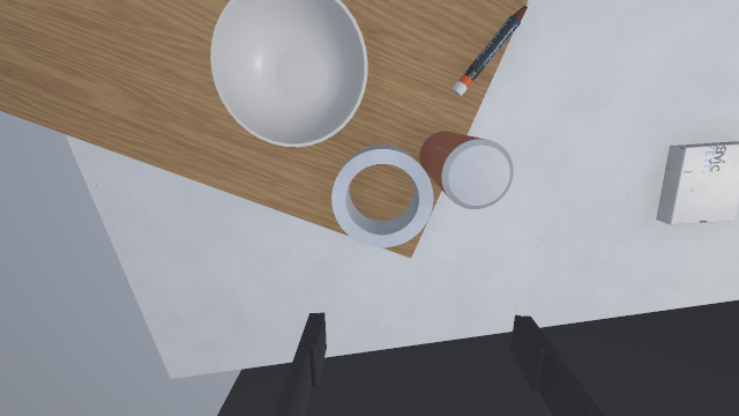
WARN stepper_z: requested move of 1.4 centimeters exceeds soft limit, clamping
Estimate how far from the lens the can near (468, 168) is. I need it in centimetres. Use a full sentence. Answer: The distance between the lens and the can near (468, 168) is 23.3 centimeters.
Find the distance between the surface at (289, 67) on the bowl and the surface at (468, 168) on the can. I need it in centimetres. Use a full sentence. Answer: The direct distance between the surface at (289, 67) on the bowl and the surface at (468, 168) on the can works out to 22.3 centimeters.
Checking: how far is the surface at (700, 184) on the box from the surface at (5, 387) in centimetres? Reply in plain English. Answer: Straight-line distance, the surface at (700, 184) on the box to the surface at (5, 387): 226.2 centimeters.
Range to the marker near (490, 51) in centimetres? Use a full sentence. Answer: The distance between the lens and the marker near (490, 51) is 32.1 centimeters.
